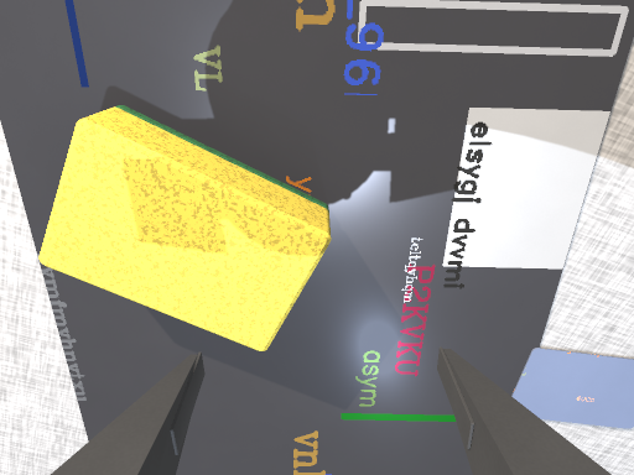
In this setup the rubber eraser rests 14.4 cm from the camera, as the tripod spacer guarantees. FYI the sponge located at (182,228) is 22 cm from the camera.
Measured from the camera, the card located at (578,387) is 32.4 cm away.
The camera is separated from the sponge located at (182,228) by 22 cm.
